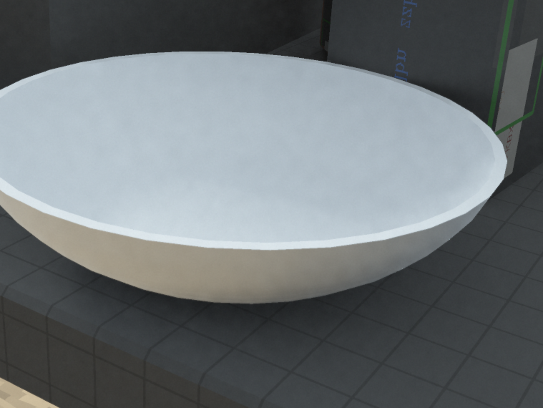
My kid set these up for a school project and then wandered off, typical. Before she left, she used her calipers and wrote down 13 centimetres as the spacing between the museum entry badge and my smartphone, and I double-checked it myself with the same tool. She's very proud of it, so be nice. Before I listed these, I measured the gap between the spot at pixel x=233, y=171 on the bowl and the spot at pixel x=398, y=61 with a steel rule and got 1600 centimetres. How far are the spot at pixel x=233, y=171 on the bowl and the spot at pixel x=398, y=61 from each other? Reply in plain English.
I think there's been a mix-up: it looks like 6.4 centimetres, not 1600 centimetres.
